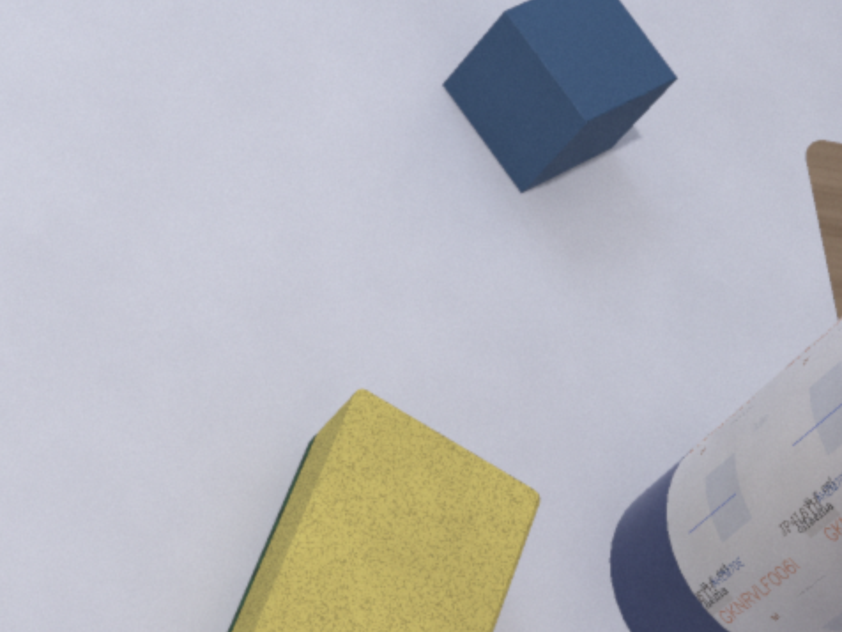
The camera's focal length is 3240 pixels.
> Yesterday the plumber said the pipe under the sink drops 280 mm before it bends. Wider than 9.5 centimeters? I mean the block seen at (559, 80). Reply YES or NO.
NO
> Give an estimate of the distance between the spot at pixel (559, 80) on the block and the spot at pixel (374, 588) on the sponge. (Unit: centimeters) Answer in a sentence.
A straight line from the spot at pixel (559, 80) on the block to the spot at pixel (374, 588) on the sponge would be 22.7 centimeters long.
